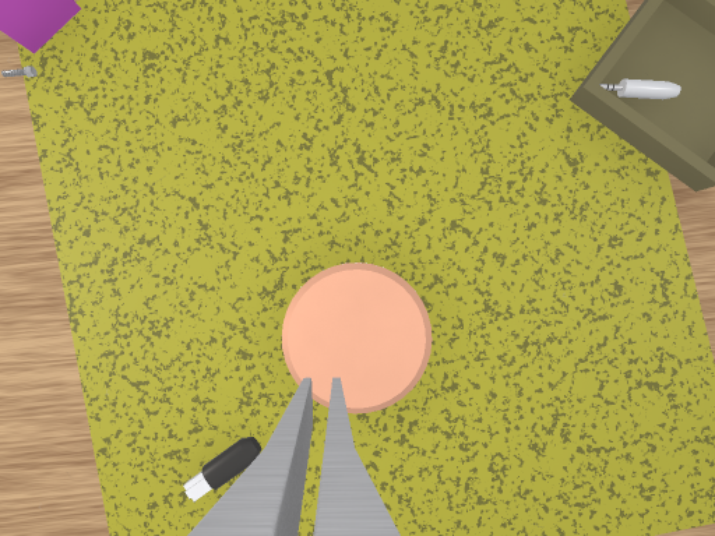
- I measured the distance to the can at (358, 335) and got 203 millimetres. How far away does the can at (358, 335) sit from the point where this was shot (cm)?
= 20.3
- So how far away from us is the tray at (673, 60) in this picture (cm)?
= 23.1
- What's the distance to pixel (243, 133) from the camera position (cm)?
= 23.6
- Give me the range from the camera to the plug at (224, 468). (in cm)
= 21.9
